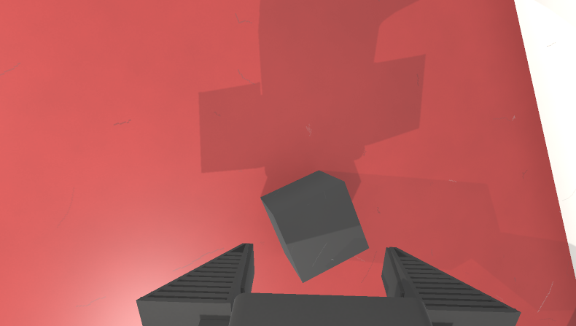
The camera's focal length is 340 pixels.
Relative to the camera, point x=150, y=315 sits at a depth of 11.9 cm.
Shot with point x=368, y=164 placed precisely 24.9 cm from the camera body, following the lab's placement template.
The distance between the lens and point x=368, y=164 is 24.9 cm.
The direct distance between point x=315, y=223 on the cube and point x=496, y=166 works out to 17.7 cm.
